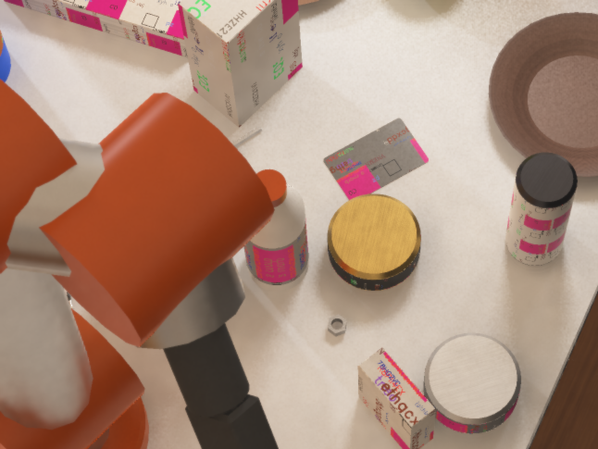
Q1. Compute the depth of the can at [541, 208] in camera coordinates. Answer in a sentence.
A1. I'd say 1.54m.

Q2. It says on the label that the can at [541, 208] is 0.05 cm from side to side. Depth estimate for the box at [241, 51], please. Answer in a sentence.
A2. It's 1.6m away.

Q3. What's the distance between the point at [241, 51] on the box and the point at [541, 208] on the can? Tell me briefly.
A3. roughly 0.3m

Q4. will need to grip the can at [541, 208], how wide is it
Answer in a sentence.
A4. I think there's been a mix-up: it looks like 0.05m, not 0.05 cm.

